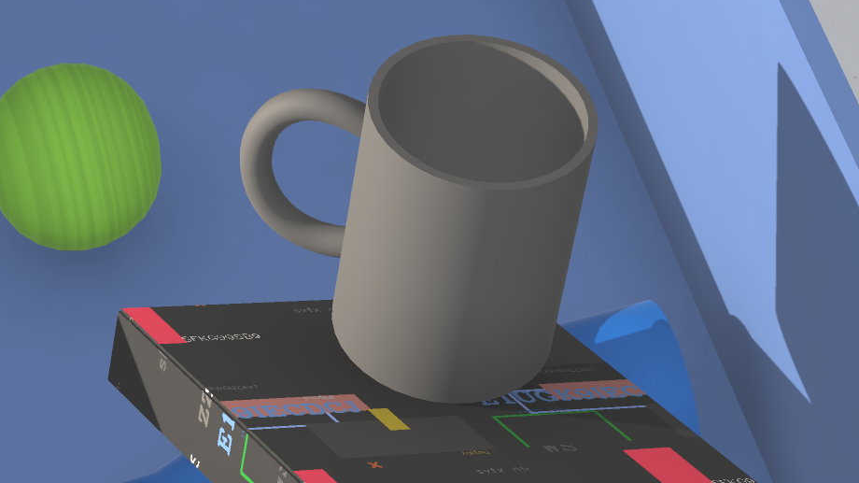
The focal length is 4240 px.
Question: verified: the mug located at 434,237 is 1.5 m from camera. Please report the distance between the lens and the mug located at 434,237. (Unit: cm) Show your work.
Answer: Depth = 150.0 cm (given)
There's nothing to calculate: the depth is 150.0 cm.
